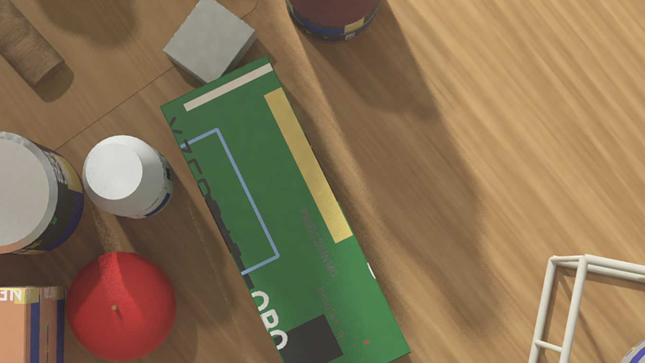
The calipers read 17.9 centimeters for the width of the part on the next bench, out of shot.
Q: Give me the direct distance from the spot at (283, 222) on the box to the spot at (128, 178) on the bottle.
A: 10.5 centimeters
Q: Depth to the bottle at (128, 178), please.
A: 98.7 centimeters
